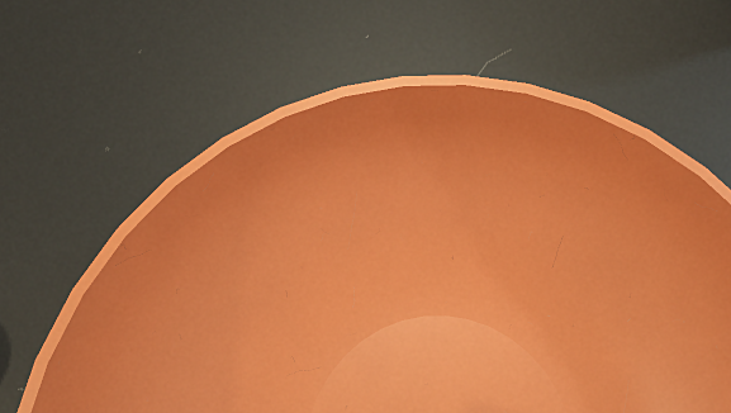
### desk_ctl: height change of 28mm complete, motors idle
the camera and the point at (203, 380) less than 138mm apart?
No

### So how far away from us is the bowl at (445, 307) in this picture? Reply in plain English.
Looks like 195mm.

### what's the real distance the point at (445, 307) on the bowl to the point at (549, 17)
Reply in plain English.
Close to 115mm.

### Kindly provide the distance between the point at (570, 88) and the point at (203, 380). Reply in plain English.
It's about 153mm.

